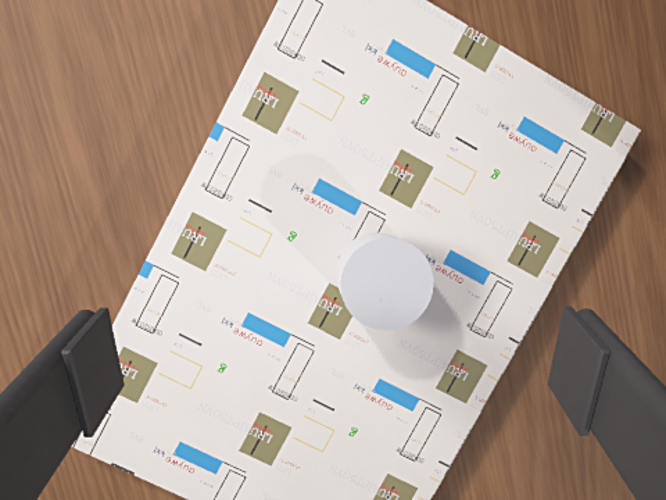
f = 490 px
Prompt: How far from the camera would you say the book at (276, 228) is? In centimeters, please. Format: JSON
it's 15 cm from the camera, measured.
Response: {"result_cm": 15}

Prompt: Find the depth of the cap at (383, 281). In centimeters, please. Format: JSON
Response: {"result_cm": 13.2}

